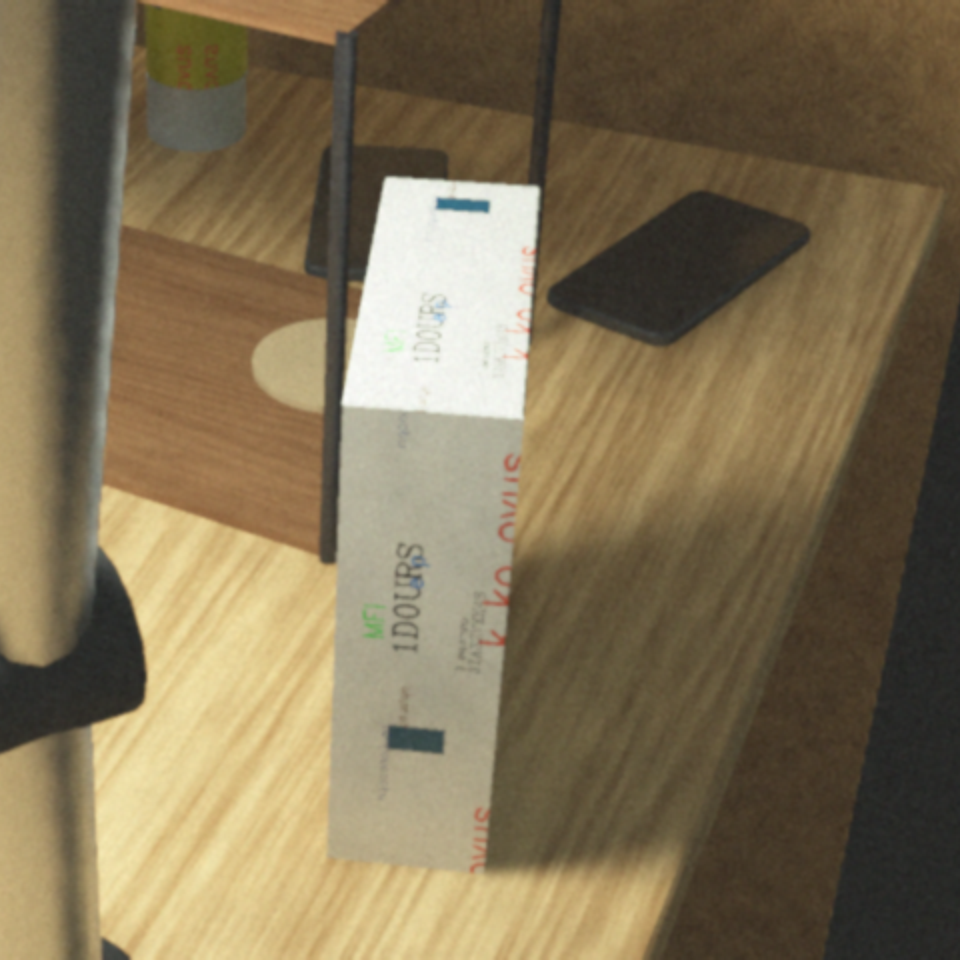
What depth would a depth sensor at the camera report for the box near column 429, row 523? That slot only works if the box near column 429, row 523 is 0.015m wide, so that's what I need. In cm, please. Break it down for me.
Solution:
Real size ≈ 5.9 cm
Endpoints: (338, 517), (513, 531)
Size in the image = √((513 - 338)² + (531 - 517)²) = 176 px
Focal length ≈ 2300 px
Distance from the camera = focal length × real size / size in the image = 2300 × 5.9 / 176 = 77.1 cm
